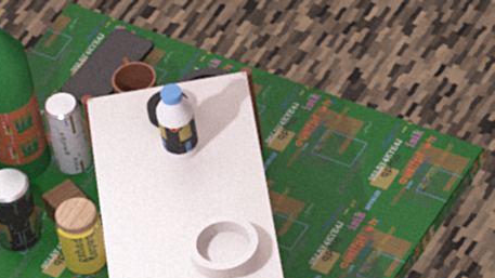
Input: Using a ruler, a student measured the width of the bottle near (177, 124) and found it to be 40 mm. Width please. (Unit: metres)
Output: 0.04 m wide.
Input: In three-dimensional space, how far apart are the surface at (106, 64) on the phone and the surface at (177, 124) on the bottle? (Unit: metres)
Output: It comes to 0.37 m.
